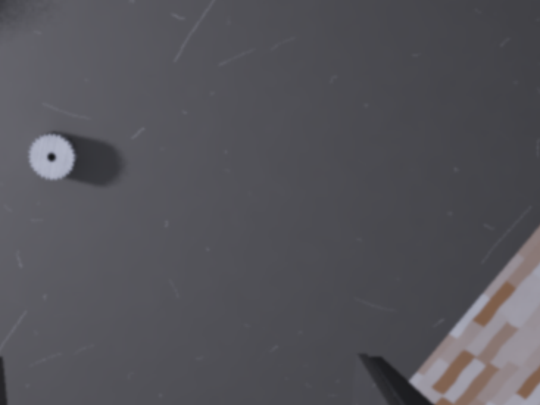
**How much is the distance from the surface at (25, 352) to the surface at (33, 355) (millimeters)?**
Roughly 5 mm

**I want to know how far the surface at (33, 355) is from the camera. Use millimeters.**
Roughly 377 mm

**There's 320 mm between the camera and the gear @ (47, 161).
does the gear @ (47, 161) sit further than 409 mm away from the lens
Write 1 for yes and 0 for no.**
0

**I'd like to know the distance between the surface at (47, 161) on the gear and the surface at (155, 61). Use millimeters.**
Roughly 79 mm

